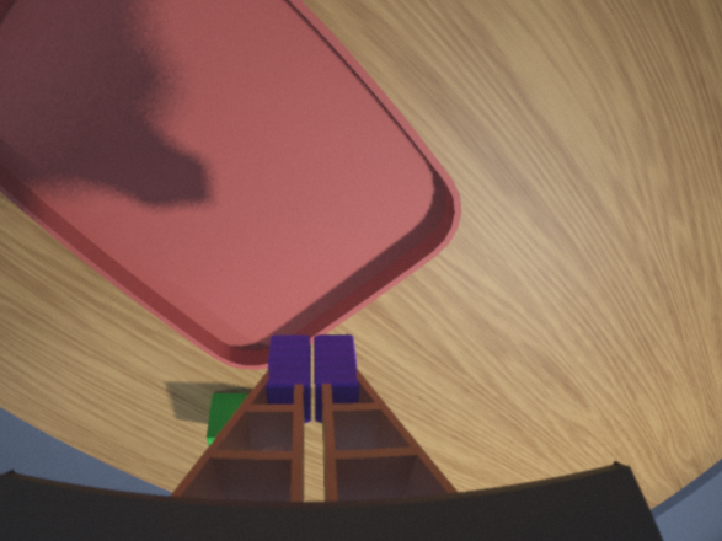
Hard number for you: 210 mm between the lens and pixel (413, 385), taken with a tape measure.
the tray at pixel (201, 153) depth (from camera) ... 131 mm.
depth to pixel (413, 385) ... 210 mm.
